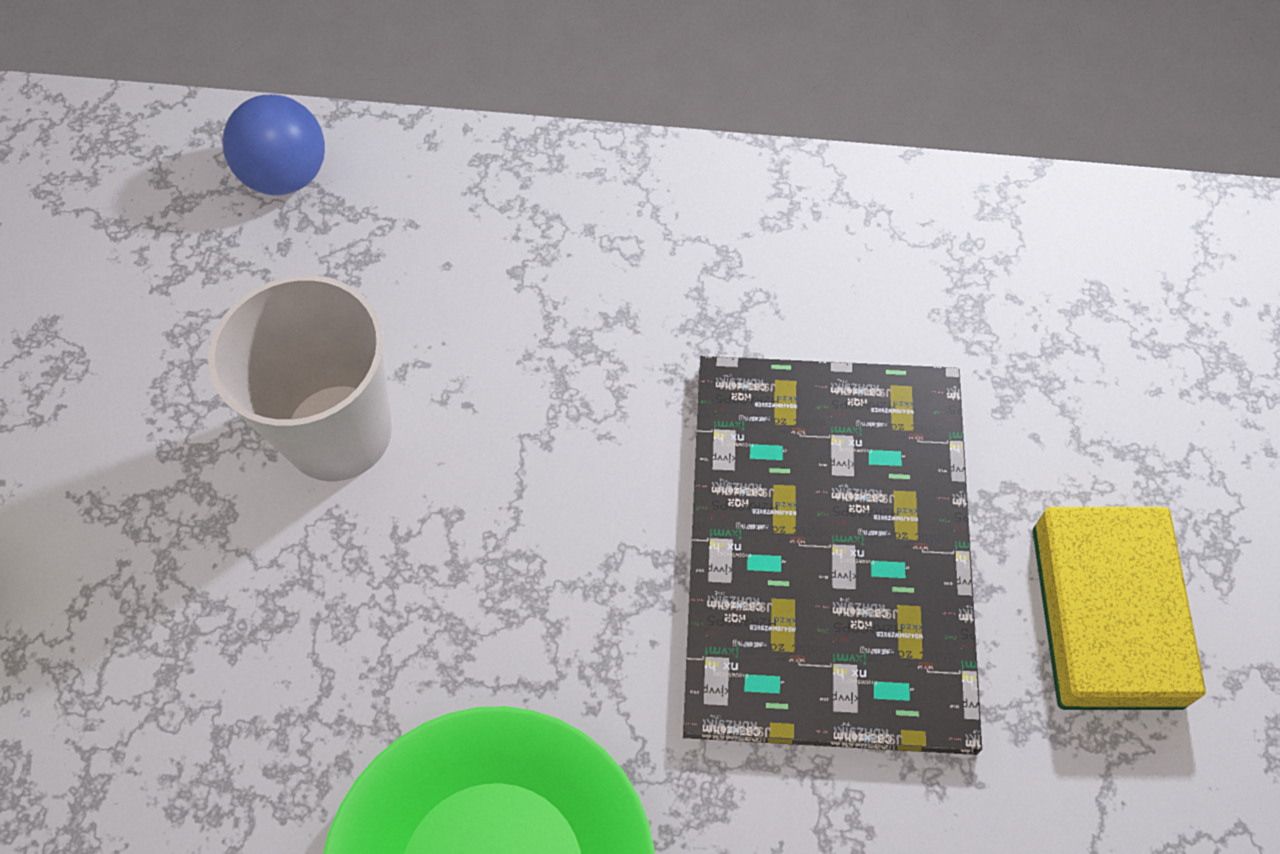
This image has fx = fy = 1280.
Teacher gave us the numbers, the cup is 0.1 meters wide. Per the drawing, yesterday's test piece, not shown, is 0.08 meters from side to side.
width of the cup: 0.1 meters.
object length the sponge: 0.09 meters.
